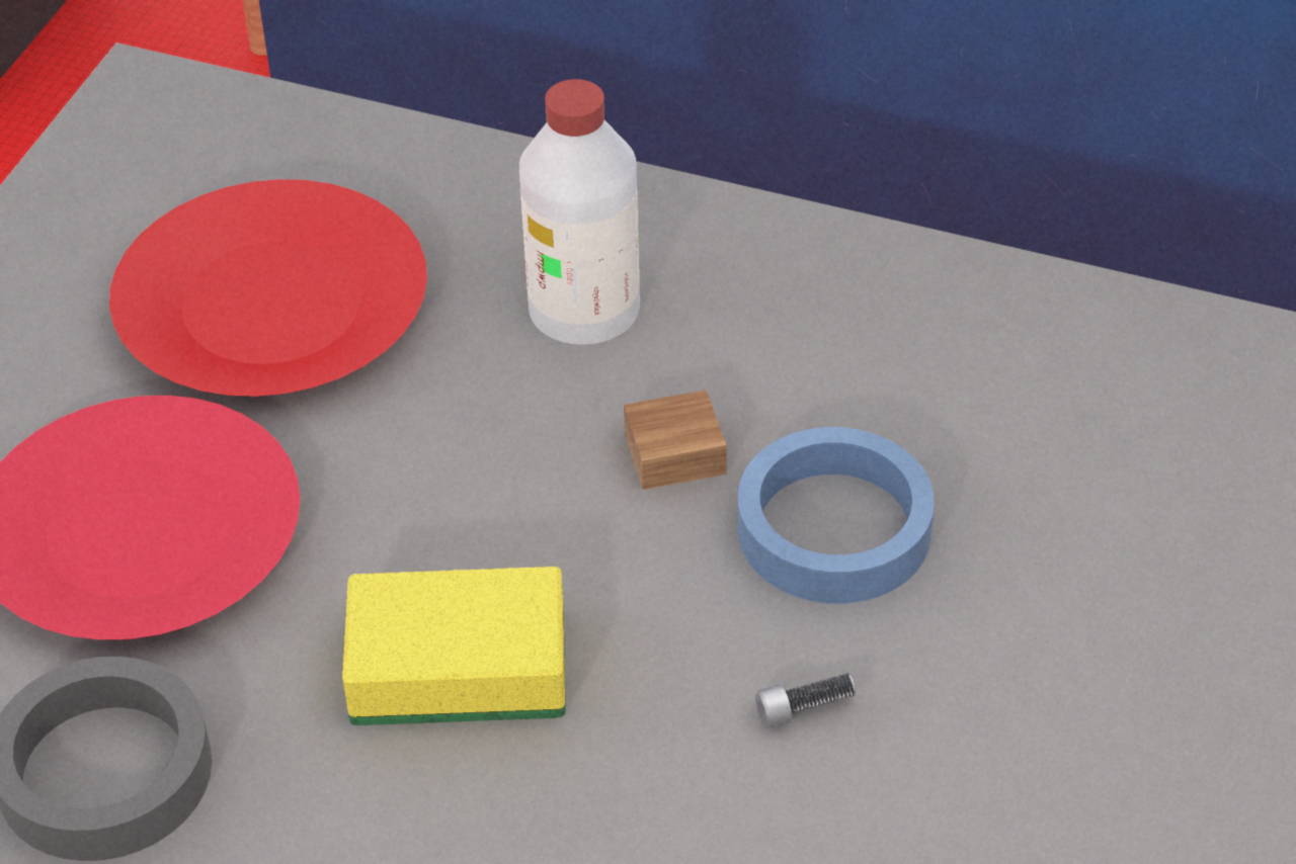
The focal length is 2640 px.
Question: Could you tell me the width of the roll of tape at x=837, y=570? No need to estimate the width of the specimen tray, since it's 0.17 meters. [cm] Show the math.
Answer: Distance ≈ 130.8 cm
Edge pixels: (738, 515), (933, 515)
Size in the image = 933 - 738 = 195 px
True size = distance * size in the image / focal length = 130.8 * 195 / 2640 = 9.7 cm
